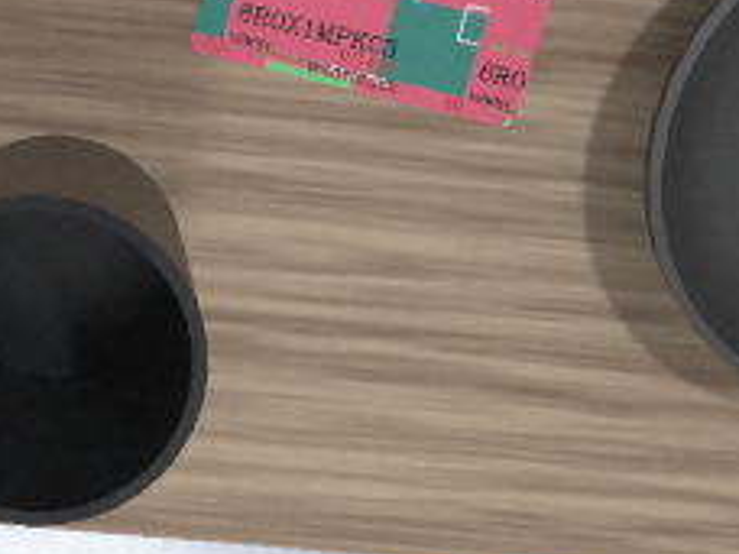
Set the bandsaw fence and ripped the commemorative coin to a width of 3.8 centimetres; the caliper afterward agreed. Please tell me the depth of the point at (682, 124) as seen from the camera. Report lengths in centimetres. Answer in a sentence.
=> In camera coordinates, the point at (682, 124) has a depth of 36.7 centimetres.
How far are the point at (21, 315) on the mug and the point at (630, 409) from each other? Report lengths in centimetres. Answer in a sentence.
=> Measured in 3D, the distance from the point at (21, 315) on the mug to the point at (630, 409) is 16.8 centimetres.
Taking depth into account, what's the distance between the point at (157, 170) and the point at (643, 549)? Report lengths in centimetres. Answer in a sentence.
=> Between the point at (157, 170) and the point at (643, 549), the distance is 17.3 centimetres.
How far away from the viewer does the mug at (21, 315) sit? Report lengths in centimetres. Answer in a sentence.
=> The distance from the camera to the mug at (21, 315) is 35.5 centimetres.
